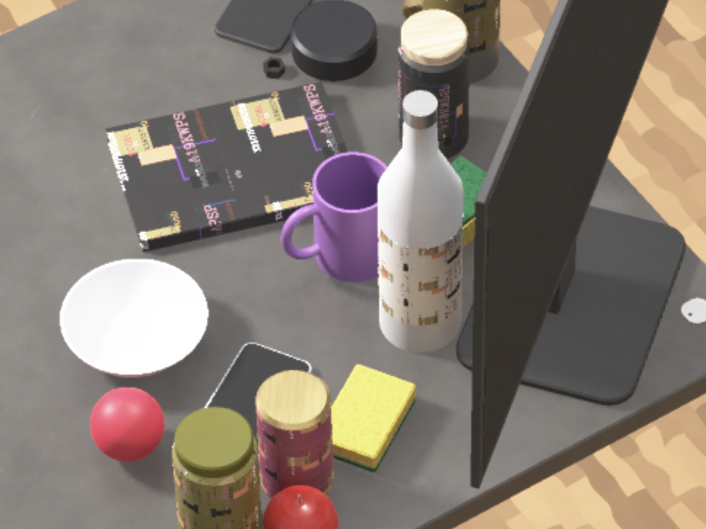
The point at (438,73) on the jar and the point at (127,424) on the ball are 1.5 ft apart.
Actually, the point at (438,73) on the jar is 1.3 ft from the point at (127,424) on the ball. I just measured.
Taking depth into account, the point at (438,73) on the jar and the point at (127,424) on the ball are 1.3 ft apart.
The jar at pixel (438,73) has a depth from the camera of 9.7 ft.
